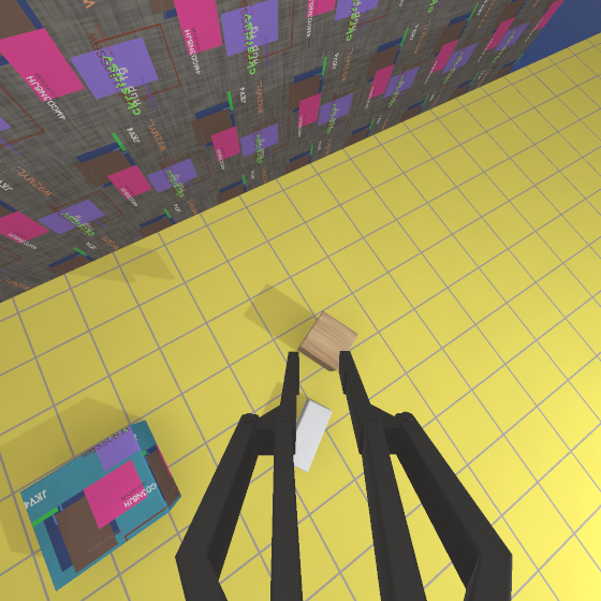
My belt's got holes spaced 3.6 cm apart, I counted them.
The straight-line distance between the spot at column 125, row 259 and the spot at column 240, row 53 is 45.4 cm.
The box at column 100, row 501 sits 19.7 cm from the camera.
